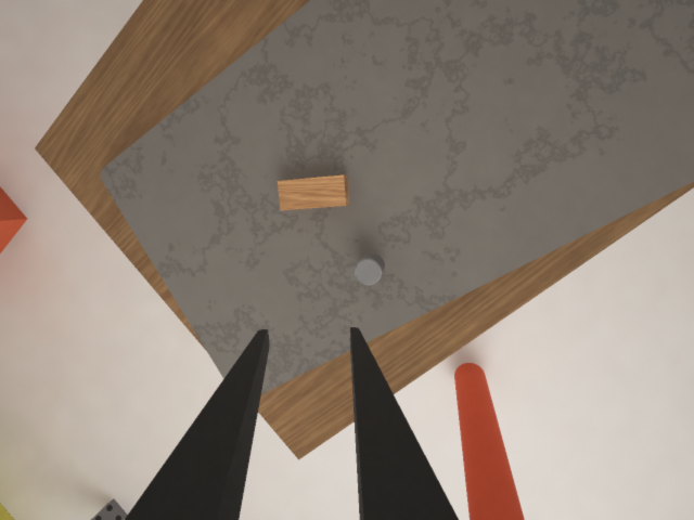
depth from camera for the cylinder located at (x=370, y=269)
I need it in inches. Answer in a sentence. The cylinder located at (x=370, y=269) sits 16.9 inches from the camera.
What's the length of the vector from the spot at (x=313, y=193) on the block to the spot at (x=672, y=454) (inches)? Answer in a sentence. Measured point to point, the spot at (x=313, y=193) on the block and the spot at (x=672, y=454) are 51.6 inches apart.
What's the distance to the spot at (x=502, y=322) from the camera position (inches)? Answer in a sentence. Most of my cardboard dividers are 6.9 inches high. The camera depth at the spot at (x=502, y=322) is 44.8 inches.
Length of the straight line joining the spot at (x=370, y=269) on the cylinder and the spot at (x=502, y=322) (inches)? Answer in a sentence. In the real scene, the spot at (x=370, y=269) on the cylinder and the spot at (x=502, y=322) are separated by 33.2 inches, point to point.
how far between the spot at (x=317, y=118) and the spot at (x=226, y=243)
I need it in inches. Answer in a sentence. Going straight from the spot at (x=317, y=118) to the spot at (x=226, y=243) covers 7.5 inches.
